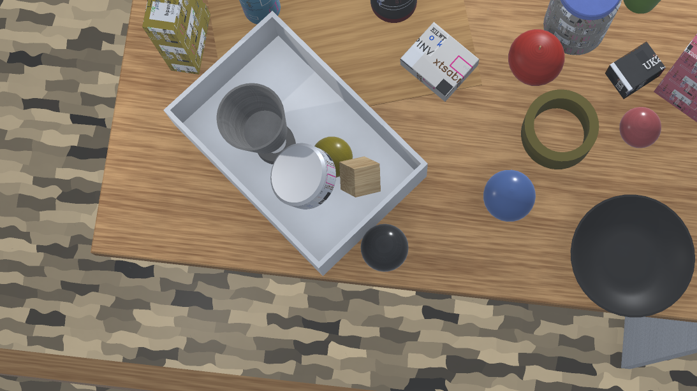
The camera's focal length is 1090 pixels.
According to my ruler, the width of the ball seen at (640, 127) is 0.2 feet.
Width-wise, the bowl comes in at 0.6 feet.
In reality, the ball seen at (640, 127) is 0.2 feet wide.
